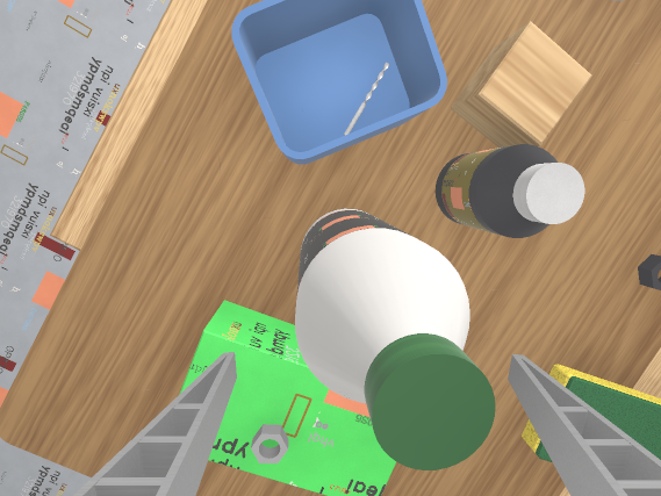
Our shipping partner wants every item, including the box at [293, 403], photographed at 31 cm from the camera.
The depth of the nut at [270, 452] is 25 cm.
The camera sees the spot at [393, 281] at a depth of 13 cm.
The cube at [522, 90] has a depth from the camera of 24 cm.
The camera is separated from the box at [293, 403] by 25 cm.
